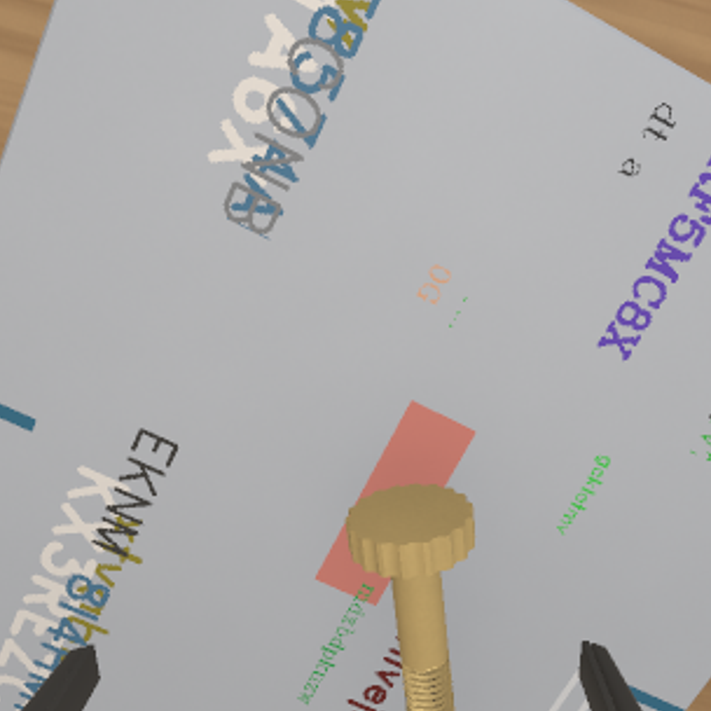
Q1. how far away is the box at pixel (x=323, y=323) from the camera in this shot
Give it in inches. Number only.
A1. 4.1

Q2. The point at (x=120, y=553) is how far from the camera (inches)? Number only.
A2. 4.5

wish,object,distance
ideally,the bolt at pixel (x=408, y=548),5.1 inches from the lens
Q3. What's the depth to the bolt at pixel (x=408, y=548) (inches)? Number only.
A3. 3.6

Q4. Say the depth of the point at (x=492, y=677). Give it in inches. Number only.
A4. 4.6

